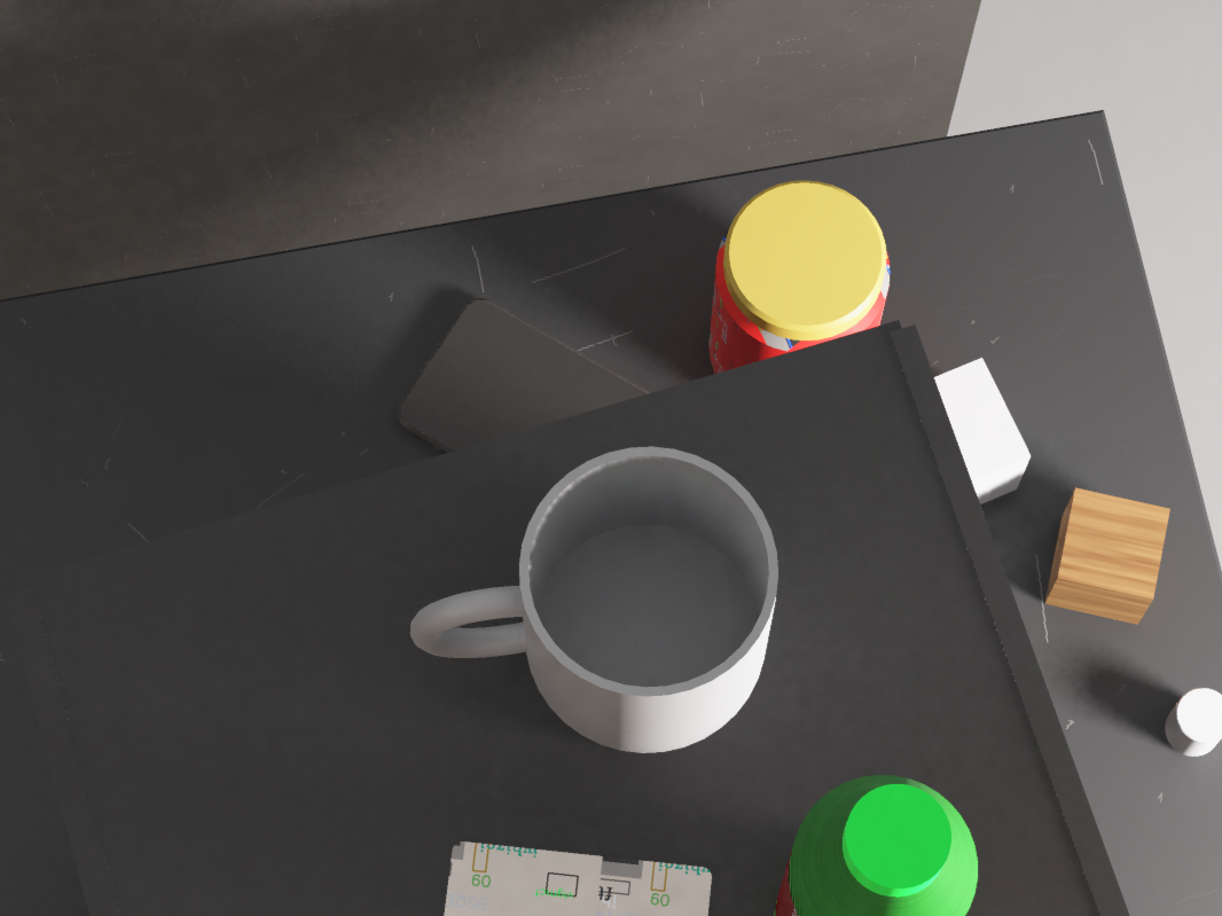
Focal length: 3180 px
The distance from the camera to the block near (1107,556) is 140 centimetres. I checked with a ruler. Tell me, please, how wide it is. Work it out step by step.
Distance from the camera ≈ 140.0 cm (your figure)
Edge pixels: (1058, 545), (1158, 567)
Size in pixels = sqrt((1158 - 1058)^2 + (567 - 545)^2) = 102 px
True size = distance from the camera * size in pixels / focal length = 140.0 * 102 / 3180 = 4.5 cm
